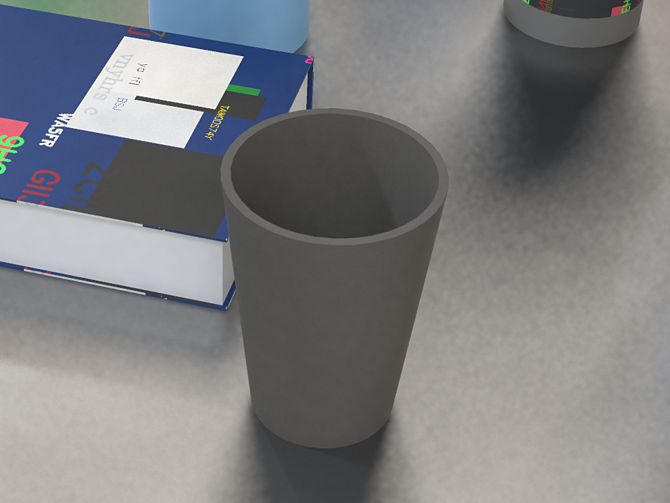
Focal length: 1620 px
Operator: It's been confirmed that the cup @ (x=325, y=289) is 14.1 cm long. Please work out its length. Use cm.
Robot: 14.1 cm
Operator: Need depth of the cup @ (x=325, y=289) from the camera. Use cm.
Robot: About 61.7 cm
